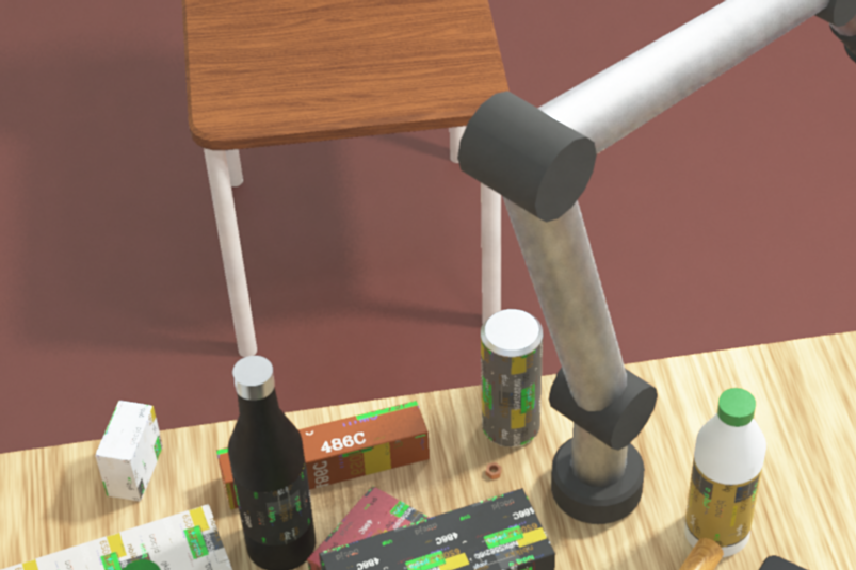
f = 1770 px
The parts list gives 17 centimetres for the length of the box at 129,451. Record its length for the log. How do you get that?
Physical span ≈ 17.0 cm (given)
So the length is 17.0 cm.
